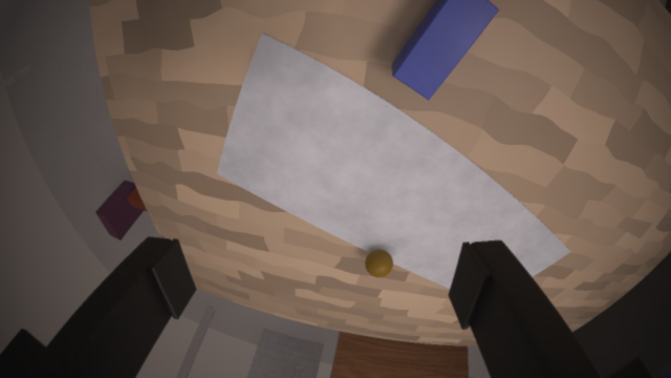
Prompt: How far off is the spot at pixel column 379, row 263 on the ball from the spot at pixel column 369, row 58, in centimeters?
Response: 26.9

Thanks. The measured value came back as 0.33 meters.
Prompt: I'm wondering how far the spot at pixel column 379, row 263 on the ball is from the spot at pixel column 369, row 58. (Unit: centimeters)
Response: 33

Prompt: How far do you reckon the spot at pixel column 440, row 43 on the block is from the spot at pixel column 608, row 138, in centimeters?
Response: 32.9

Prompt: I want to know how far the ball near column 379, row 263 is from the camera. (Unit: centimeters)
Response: 45.1

